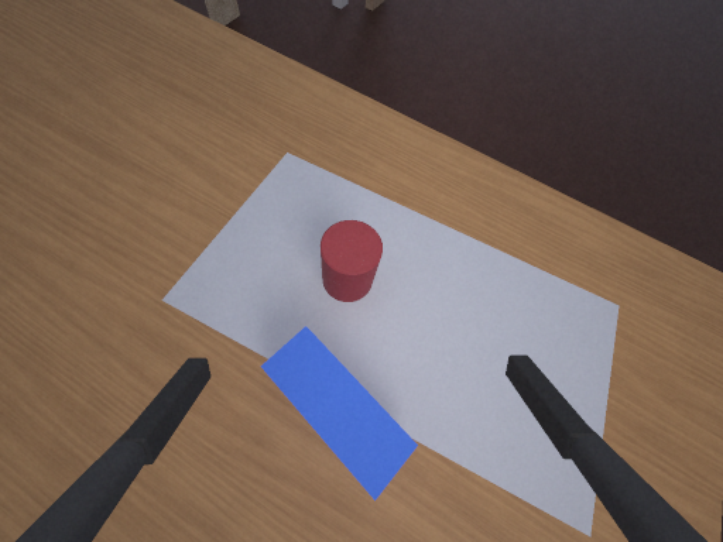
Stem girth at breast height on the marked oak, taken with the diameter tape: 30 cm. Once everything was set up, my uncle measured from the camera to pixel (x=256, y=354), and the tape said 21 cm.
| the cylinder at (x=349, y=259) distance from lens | 19 cm |
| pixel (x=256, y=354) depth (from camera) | 21 cm |
